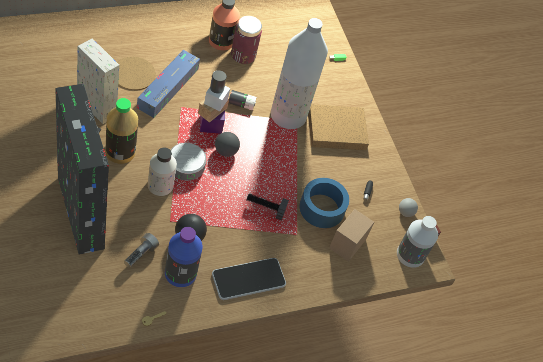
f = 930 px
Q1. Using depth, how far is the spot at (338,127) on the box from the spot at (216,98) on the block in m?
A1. 0.32 meters

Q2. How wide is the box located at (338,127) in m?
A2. 0.14 meters

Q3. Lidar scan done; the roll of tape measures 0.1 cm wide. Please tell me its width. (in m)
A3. About 0.1 meters, going by the photo. Is 0.1 cm a typo?

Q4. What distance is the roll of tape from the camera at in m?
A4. 2.1 meters

